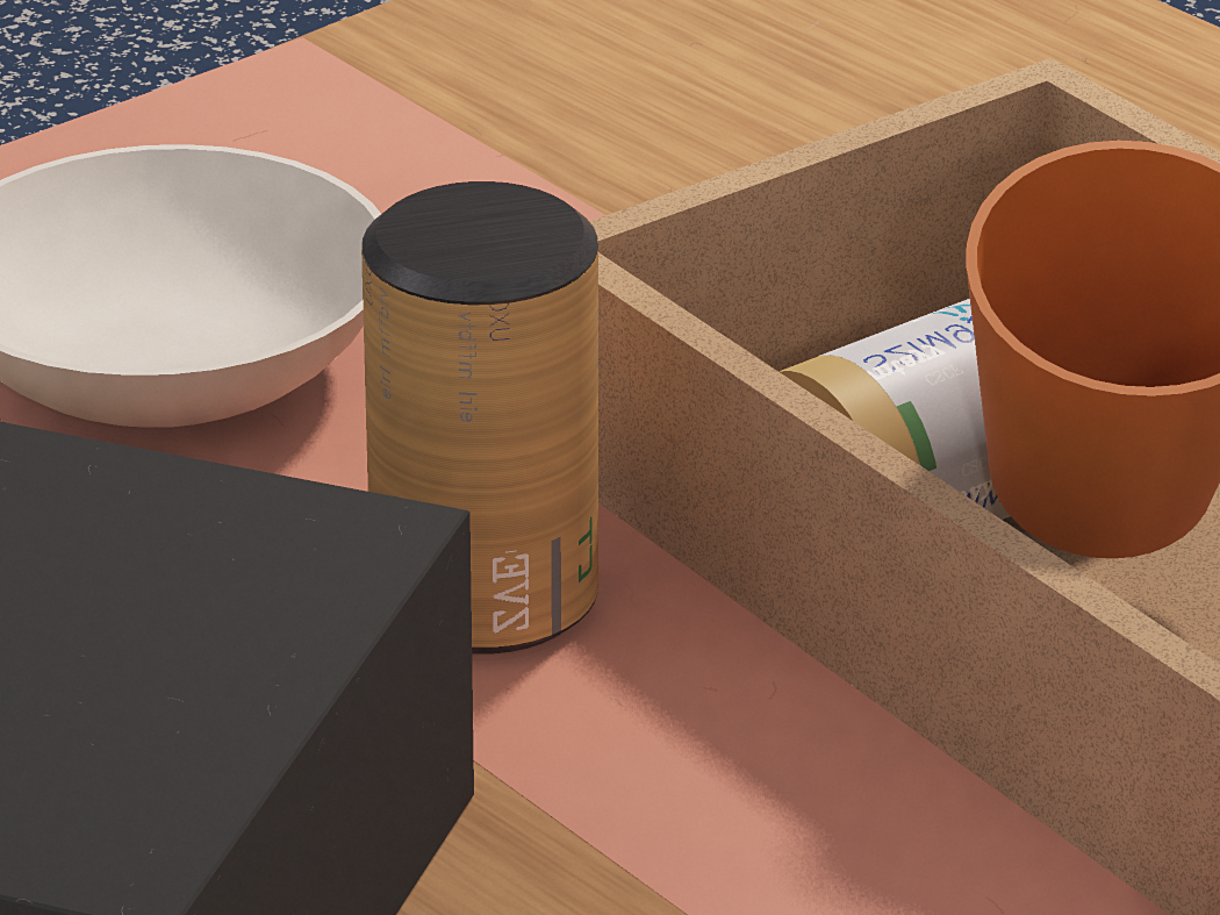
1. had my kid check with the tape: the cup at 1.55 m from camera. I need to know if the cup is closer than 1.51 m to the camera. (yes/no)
No
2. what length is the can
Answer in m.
Approx. 0.14 m
